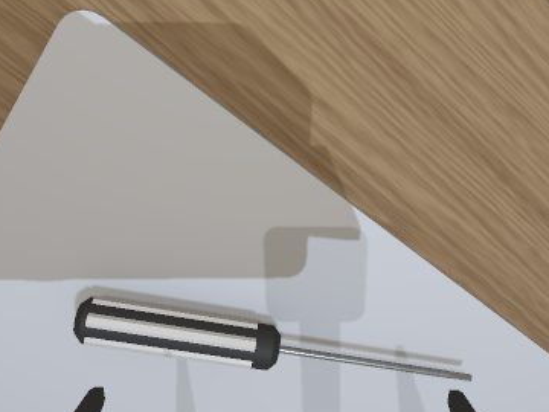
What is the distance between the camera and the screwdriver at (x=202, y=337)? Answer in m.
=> 0.191 meters.
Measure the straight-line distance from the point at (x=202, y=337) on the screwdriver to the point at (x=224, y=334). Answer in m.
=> 0.009 meters.
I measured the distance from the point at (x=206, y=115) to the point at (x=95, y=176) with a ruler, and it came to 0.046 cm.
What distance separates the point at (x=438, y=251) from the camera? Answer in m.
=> 0.203 meters.
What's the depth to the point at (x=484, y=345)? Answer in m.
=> 0.217 meters.
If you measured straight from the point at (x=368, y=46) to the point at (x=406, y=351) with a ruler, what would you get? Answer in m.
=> 0.127 meters.
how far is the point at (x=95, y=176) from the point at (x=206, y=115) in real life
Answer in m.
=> About 0.046 meters, going by the photo. Is 0.046 cm a typo?
